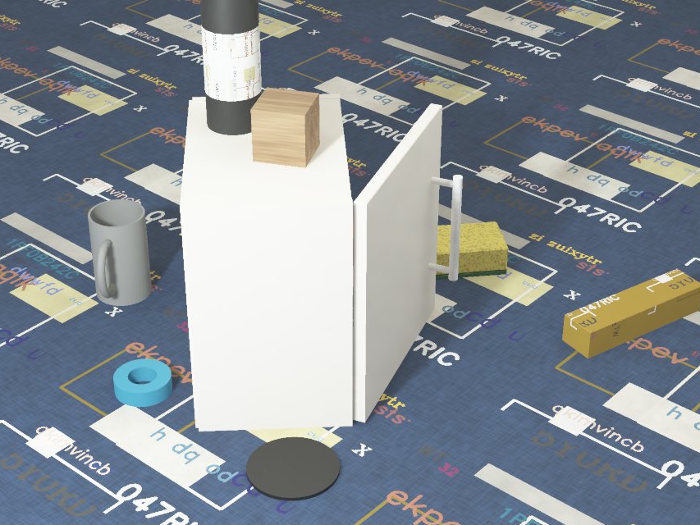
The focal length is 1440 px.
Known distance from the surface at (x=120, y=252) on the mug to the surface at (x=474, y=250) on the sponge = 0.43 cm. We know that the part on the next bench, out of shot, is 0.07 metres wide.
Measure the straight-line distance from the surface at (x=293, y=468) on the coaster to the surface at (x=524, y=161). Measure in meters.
0.75 metres
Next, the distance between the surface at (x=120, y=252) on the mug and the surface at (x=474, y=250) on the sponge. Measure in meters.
It looks closer to 0.43 metres, so I'd double-check that 0.43 cm.
